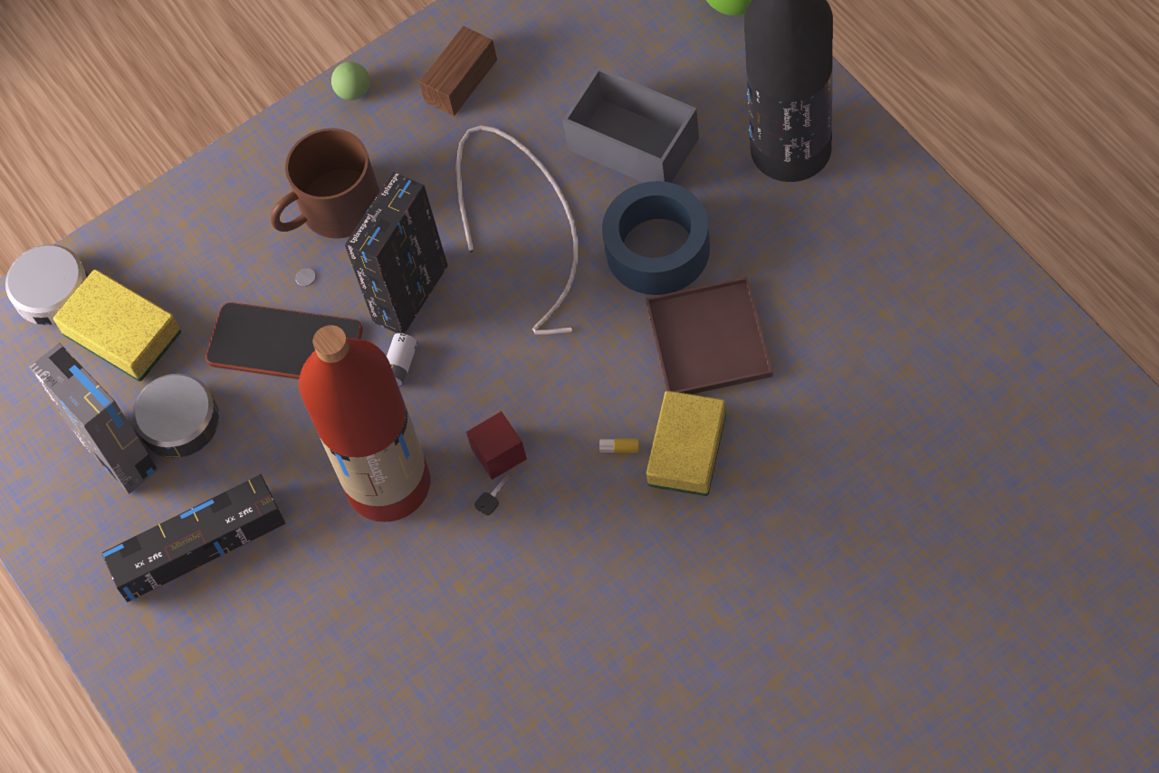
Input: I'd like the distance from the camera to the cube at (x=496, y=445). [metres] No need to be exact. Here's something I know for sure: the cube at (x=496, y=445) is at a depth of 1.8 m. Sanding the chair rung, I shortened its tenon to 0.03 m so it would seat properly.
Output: 1.8 m
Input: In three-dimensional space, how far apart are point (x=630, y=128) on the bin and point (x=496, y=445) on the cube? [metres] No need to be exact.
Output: 0.3 m
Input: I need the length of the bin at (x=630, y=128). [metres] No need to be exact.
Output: 0.1 m
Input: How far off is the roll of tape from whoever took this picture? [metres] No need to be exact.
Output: 1.9 m
